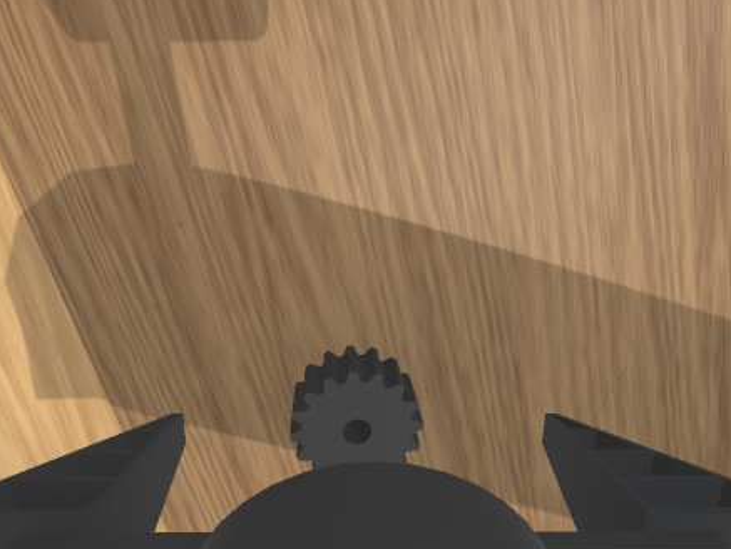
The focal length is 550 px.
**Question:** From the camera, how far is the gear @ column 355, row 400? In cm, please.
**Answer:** 16

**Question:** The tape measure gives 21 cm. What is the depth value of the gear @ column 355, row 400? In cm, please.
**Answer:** 21

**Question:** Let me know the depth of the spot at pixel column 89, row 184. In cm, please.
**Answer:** 20

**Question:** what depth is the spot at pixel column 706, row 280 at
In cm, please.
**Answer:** 23

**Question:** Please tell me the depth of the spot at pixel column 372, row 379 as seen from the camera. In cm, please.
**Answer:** 21

